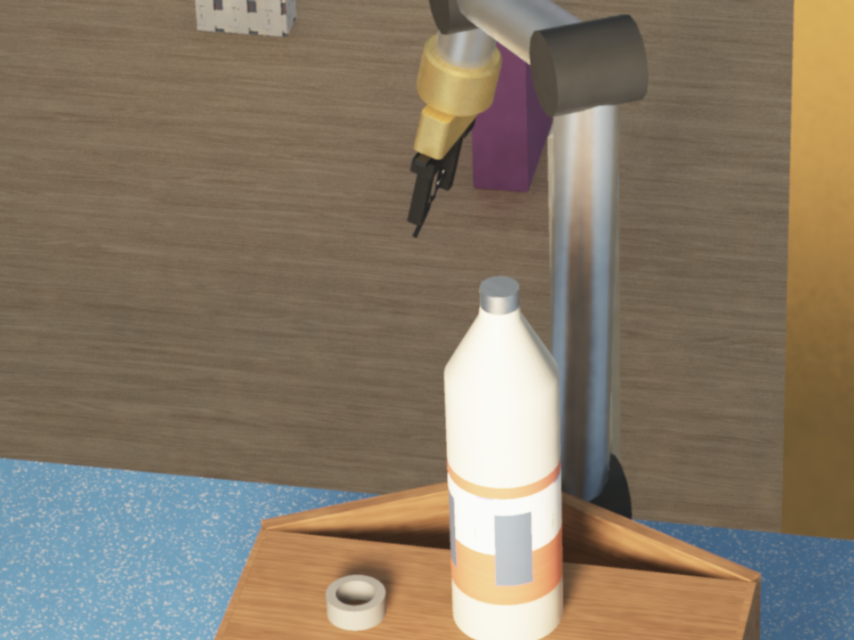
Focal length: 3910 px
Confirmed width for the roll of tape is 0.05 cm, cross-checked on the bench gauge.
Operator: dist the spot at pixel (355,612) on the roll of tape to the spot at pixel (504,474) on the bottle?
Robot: 0.19 m
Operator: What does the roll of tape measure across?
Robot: 0.05 cm can't be right. It looks like about 0.05 m.
